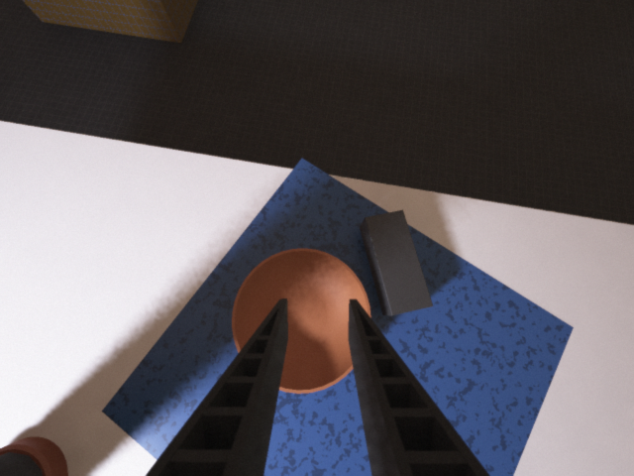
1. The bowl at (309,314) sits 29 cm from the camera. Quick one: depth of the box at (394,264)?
27.2 cm from the camera.
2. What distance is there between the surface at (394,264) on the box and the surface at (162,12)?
126.1 cm
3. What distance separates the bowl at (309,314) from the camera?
29 cm, as you mentioned.
